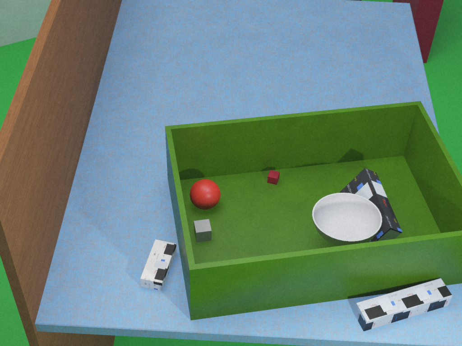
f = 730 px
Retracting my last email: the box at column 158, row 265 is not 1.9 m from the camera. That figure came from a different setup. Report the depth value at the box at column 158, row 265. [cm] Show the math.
Actual size ≈ 5.2 cm
Opposite edges: (147, 261), (170, 269)
Size in pixels = sqrt((170 - 147)^2 + (269 - 261)^2) = 24 px
Distance = focal length * actual size / size in pixels = 730 * 5.2 / 24 = 158.2 cm
